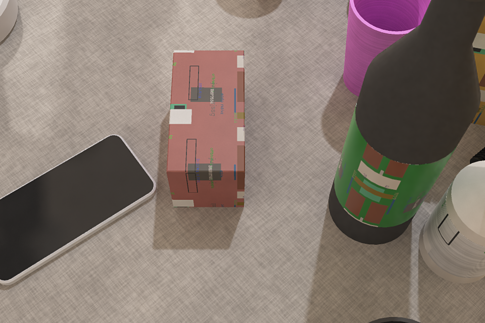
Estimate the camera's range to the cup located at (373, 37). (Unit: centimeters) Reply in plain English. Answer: Its depth is about 55.1 centimeters.
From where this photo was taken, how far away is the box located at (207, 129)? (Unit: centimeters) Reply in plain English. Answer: Roughly 54.2 centimeters.
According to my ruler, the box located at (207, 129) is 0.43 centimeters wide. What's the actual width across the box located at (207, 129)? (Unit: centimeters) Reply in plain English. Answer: 0.43 centimeters can't be right. It looks like about 6.4 centimeters.
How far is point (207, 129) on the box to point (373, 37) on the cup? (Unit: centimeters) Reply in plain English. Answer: Roughly 16.2 centimeters in a straight line.
